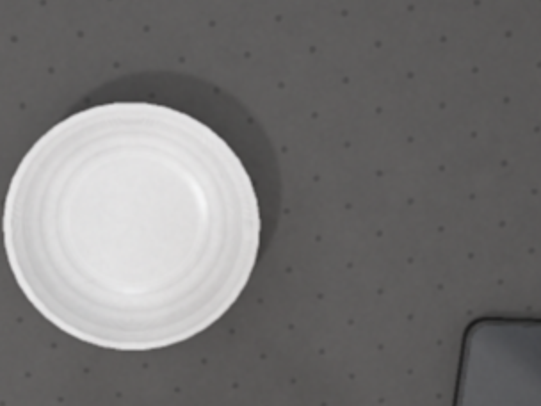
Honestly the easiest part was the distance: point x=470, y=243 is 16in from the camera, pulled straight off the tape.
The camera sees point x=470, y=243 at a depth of 16in.
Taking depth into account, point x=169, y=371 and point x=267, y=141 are 5.5in apart.
